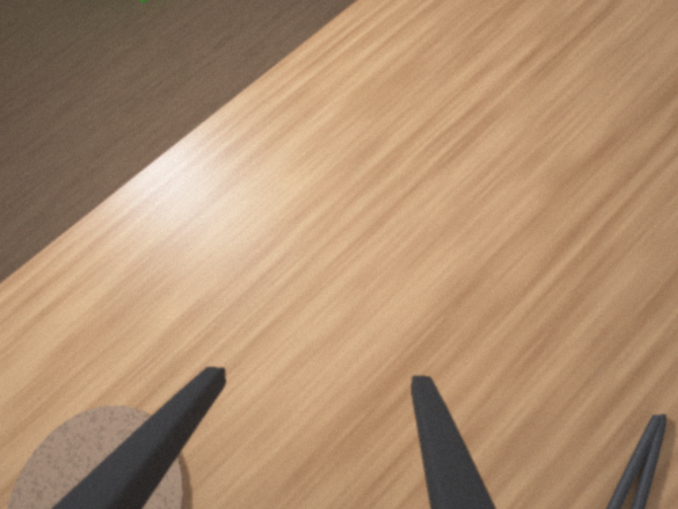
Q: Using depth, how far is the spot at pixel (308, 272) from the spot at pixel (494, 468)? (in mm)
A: 132
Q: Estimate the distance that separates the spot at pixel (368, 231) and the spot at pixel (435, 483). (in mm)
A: 158
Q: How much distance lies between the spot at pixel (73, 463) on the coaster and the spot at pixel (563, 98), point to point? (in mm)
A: 337
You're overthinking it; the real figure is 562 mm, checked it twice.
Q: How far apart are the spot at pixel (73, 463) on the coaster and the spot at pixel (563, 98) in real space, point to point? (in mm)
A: 562
